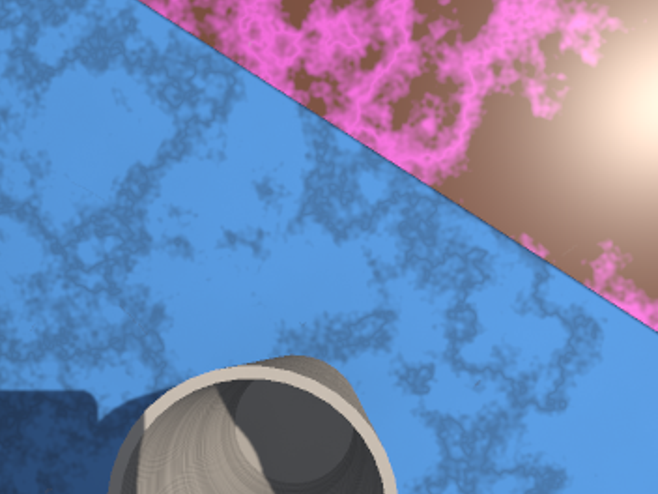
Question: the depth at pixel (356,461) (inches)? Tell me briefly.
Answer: About 7.8 inches from the camera.

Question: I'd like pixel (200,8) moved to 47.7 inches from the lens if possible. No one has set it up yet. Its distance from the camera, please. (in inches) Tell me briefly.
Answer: Somewhere near 8.9 inches.

